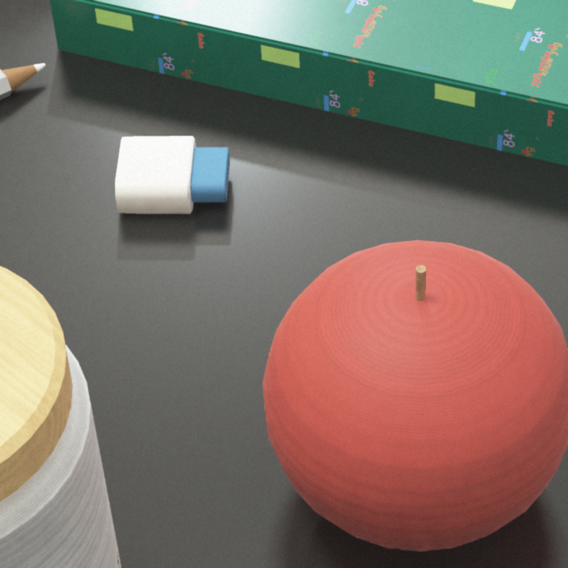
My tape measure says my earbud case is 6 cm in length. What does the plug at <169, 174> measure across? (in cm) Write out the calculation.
Distance ≈ 57.6 cm
Edges: (116, 174), (228, 174)
Size in pixels = 228 - 116 = 112 px
Focal length ≈ 1880 px
Actual size = distance * size in pixels / focal length = 57.6 * 112 / 1880 = 3.4 cm
